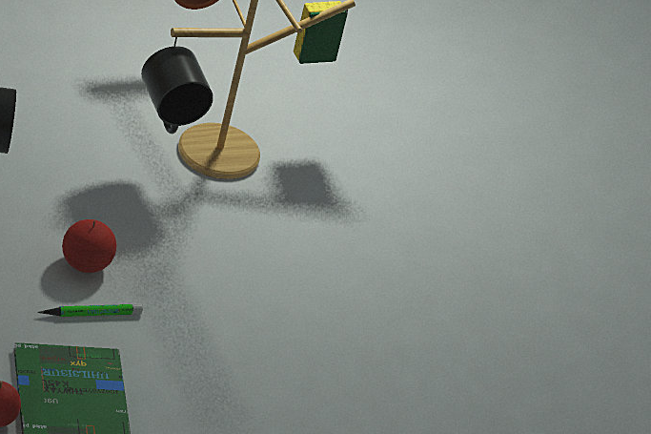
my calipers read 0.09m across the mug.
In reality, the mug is 0.09m wide.
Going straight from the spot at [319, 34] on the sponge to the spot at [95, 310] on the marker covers 0.63m.
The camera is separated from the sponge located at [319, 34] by 5.09m.
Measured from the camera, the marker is 4.78m away.
